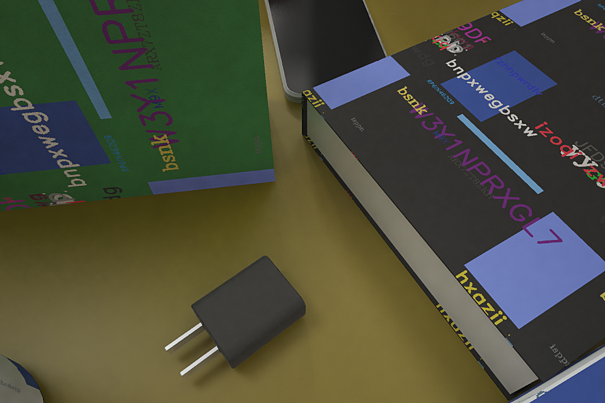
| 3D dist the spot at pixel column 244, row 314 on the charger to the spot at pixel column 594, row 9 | 0.274 meters |
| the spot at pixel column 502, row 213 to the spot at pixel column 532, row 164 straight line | 0.034 meters |
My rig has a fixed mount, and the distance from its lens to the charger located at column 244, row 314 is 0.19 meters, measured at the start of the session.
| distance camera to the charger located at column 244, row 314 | 0.19 meters |
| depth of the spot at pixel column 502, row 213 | 0.197 meters |
